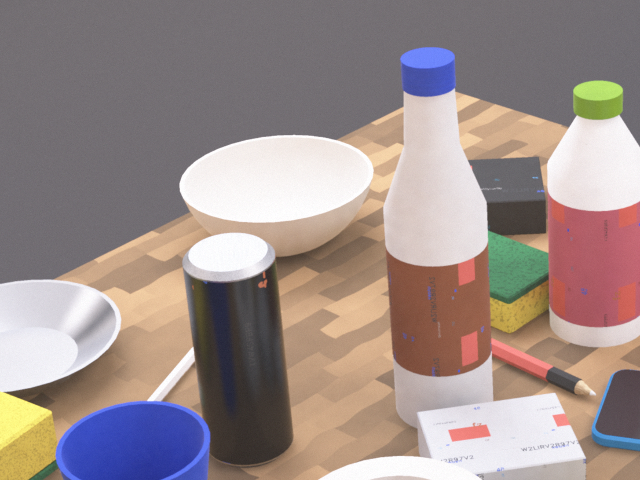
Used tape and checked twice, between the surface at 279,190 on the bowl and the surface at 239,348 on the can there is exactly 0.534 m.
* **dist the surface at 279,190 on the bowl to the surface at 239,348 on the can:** 0.534 m
